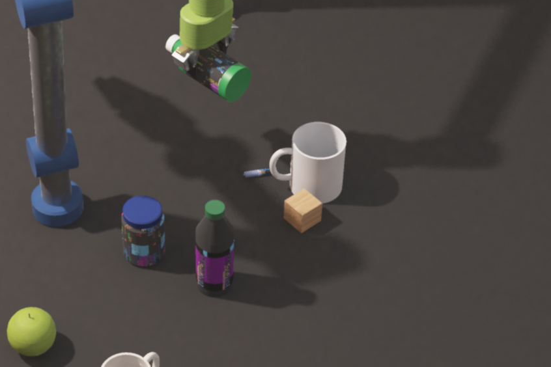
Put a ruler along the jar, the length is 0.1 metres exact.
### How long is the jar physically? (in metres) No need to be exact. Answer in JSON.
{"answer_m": 0.1}

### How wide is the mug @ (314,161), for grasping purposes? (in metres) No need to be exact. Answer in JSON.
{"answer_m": 0.1}

